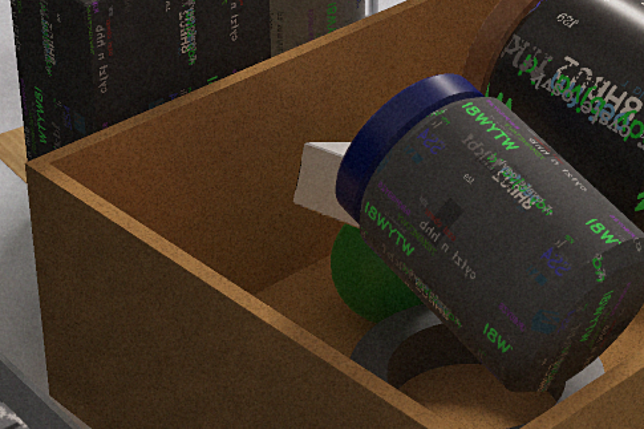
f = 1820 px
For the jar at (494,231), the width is 72mm.
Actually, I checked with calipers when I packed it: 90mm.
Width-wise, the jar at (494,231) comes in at 90mm.
